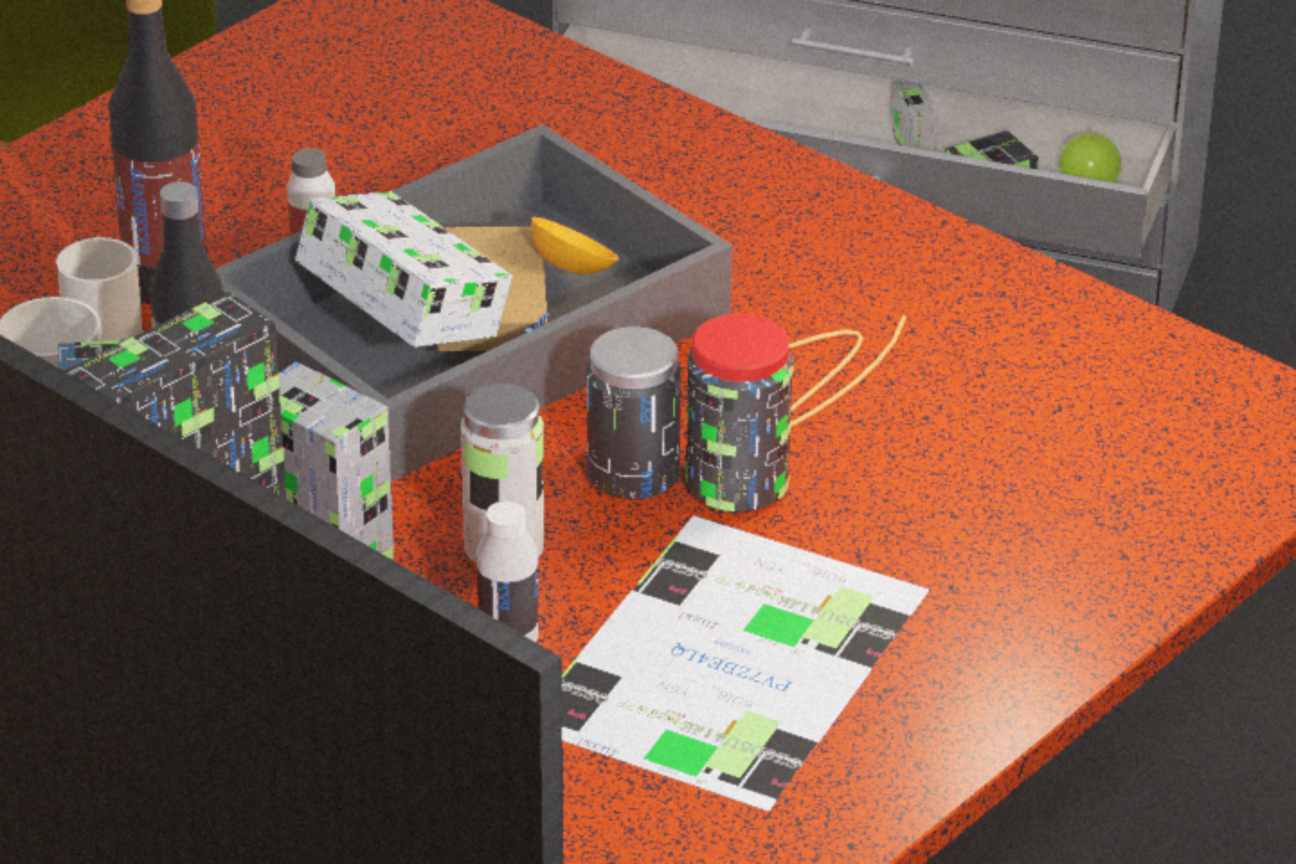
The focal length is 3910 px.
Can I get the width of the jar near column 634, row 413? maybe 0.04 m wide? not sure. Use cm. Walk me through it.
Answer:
Distance from the camera ~ 318.2 cm
Edges: (587, 413), (679, 413)
Span in pixels = 679 - 587 = 92 px
Physical span = distance from the camera * span in pixels / focal length = 318.2 * 92 / 3910 = 7.5 cm
